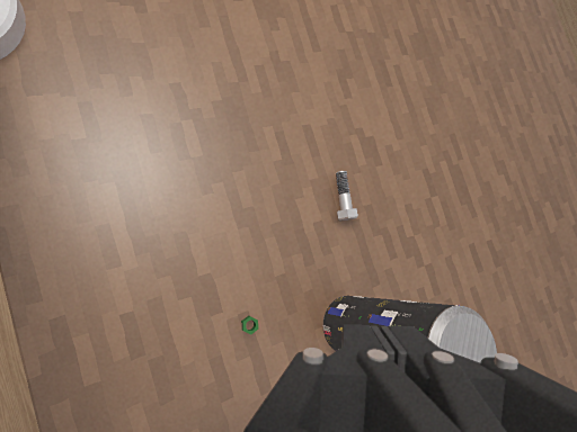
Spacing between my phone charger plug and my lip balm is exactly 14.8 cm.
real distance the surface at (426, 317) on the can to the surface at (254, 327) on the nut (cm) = 14
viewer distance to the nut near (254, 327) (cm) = 27.1
